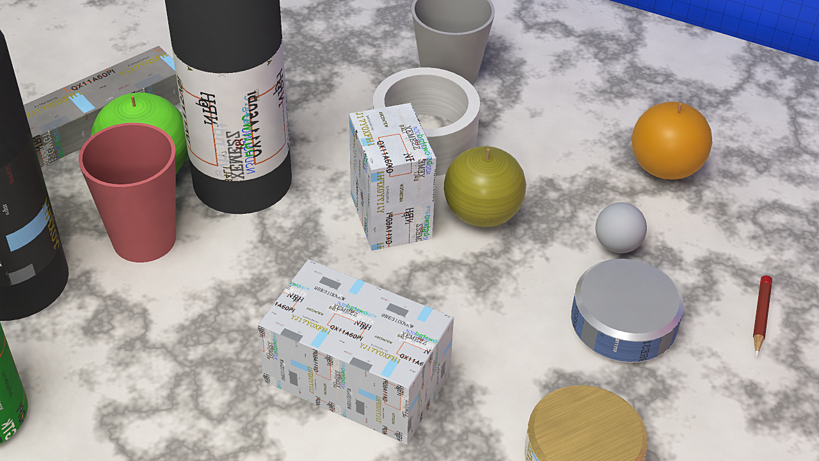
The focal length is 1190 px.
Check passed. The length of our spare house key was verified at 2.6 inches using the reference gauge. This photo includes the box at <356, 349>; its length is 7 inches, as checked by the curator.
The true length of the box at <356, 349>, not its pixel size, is 7 inches.
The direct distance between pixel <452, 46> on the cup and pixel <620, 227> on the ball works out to 12 inches.
